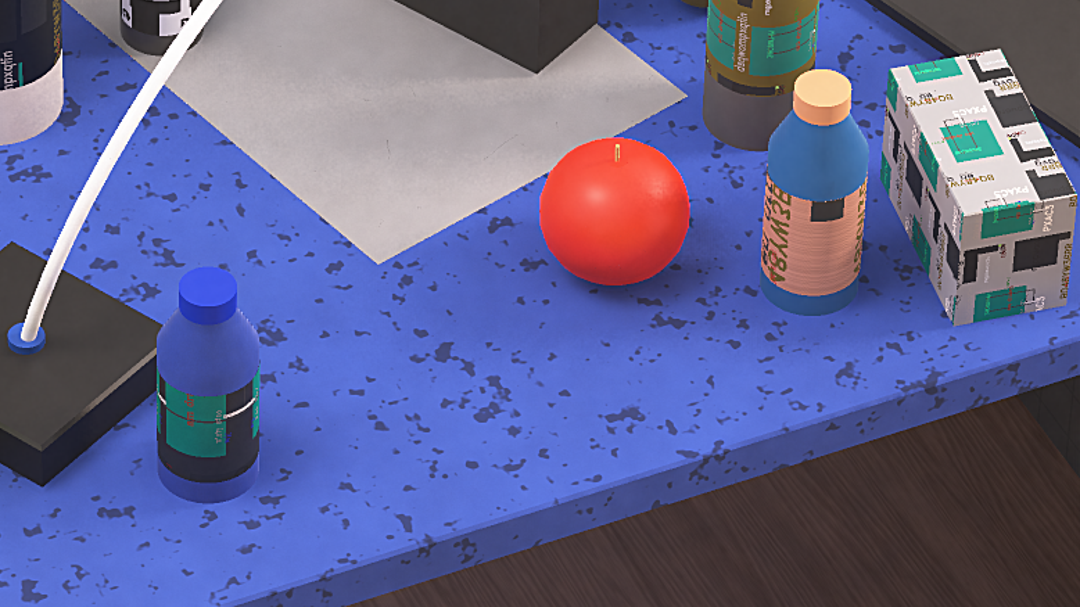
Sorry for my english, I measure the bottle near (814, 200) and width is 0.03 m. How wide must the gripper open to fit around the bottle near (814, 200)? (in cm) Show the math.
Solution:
True size ≈ 3.0 cm (given)
So the width is 3.0 cm.
